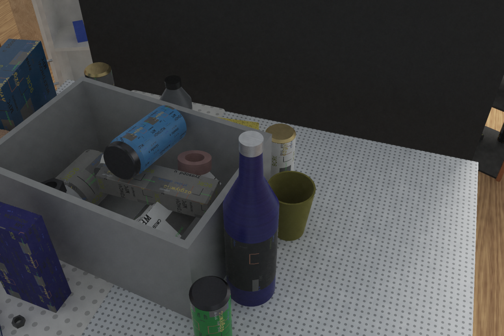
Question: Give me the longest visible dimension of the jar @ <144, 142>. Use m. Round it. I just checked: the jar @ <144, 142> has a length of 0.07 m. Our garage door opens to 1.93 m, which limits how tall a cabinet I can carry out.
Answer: 0.07 m

